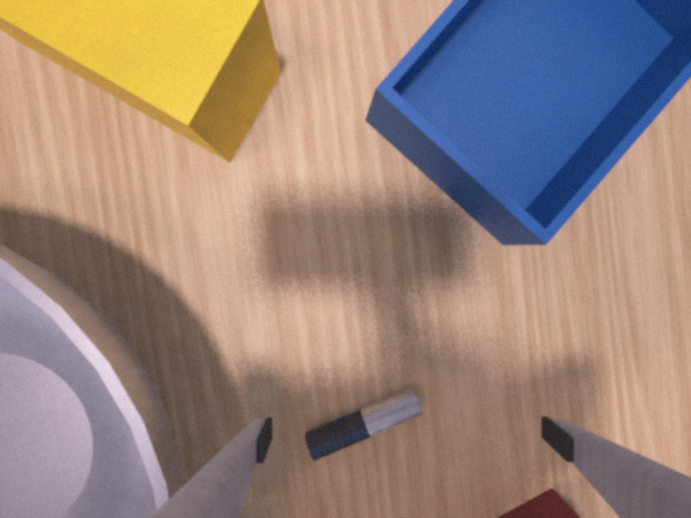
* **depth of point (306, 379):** 15cm
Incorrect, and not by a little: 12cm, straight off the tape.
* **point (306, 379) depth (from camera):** 12cm
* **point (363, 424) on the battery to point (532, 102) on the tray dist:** 11cm
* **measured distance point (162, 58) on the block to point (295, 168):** 5cm
